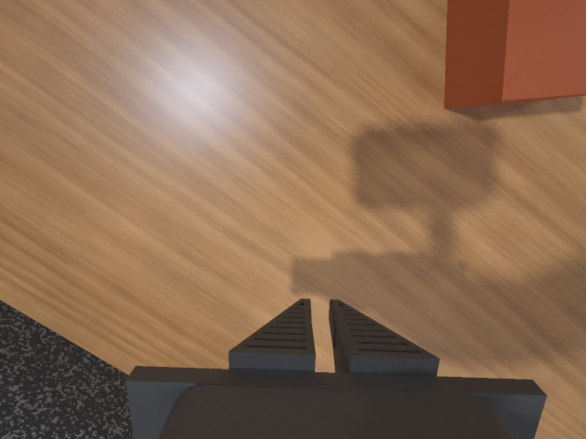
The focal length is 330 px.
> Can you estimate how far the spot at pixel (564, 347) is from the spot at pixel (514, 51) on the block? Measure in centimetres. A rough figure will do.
19
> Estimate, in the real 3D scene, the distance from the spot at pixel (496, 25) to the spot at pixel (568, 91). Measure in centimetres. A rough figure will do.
4
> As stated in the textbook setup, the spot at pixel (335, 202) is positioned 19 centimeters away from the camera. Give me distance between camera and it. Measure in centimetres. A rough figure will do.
19
